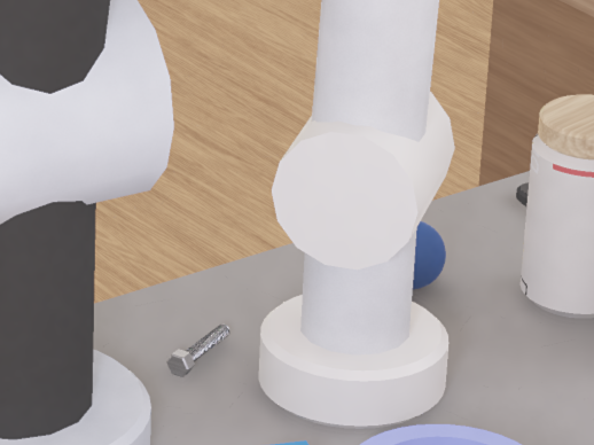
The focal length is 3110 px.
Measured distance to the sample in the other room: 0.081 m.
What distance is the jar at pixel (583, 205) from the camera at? 1.73 m.
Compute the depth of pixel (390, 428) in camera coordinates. 1.64 m.
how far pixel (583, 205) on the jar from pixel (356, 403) 0.19 m.
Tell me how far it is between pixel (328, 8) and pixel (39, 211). 0.19 m.
